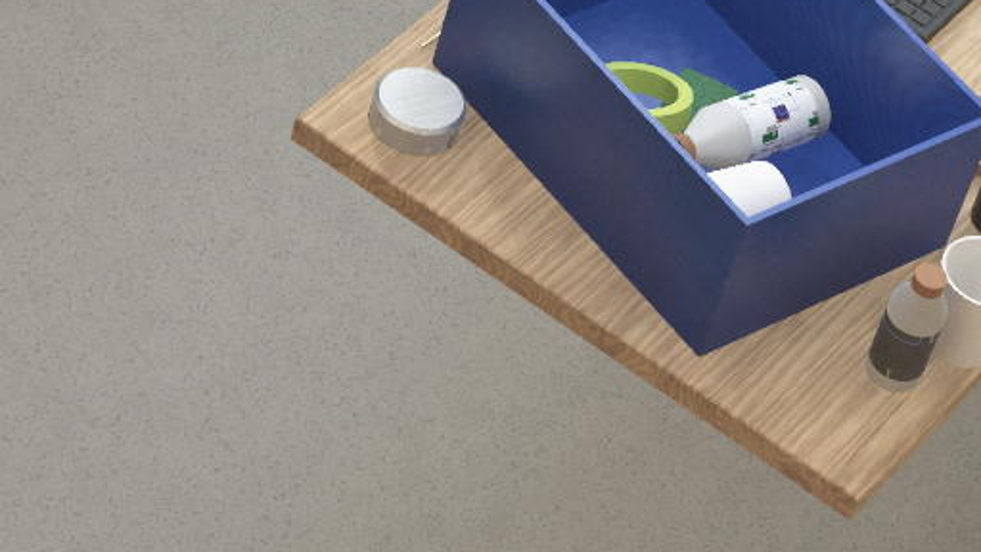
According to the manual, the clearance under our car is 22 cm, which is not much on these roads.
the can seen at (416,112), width 8 cm
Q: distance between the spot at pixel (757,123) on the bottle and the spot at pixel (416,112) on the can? 31 cm
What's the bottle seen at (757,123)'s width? 6 cm
